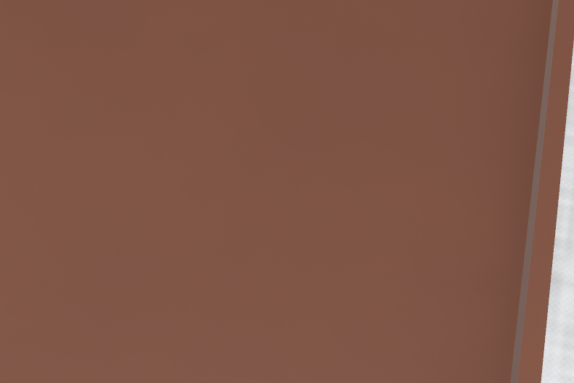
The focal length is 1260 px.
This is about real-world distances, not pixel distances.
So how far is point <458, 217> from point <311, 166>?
Approximately 2 inches.

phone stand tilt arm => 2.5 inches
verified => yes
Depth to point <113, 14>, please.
Point <113, 14> sits about 17.8 inches away.

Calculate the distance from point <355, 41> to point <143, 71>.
My estimate is 3 inches.

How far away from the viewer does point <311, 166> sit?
Approximately 16.5 inches.

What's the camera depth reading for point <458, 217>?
Depth: 16.2 inches.

